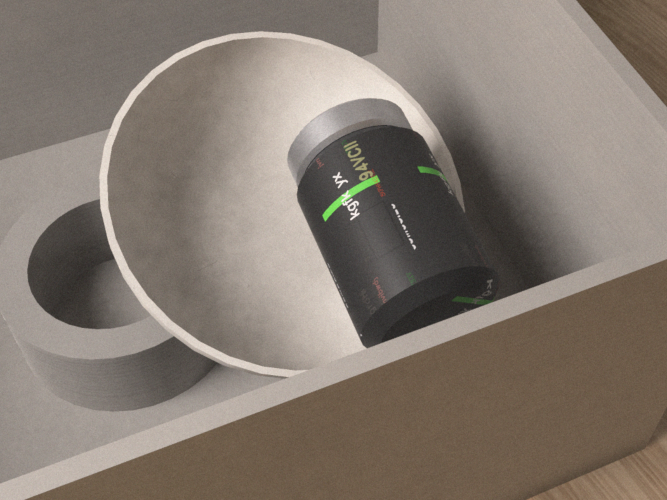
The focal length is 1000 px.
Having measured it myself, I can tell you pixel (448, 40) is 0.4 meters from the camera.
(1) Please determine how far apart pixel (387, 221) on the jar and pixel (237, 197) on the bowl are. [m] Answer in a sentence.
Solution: I get 0.09 meters.
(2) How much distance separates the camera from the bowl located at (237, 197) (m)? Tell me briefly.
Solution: 0.37 meters.
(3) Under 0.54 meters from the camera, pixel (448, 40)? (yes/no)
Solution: Yes.
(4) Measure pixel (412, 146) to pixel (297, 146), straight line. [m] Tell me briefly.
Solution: 0.04 meters
